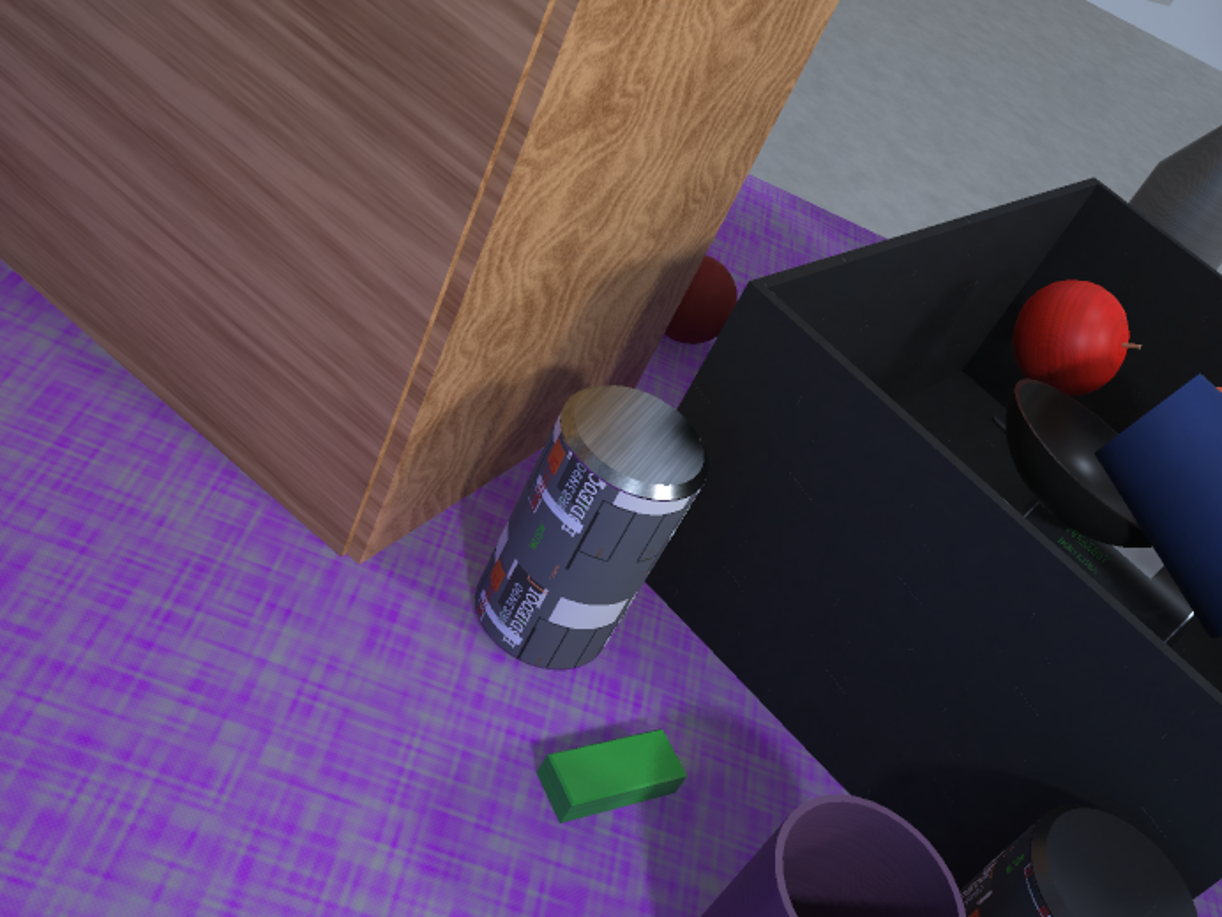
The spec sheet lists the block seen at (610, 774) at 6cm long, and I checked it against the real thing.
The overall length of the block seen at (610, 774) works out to 6cm.
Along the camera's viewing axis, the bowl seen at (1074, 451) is 73.6cm out.
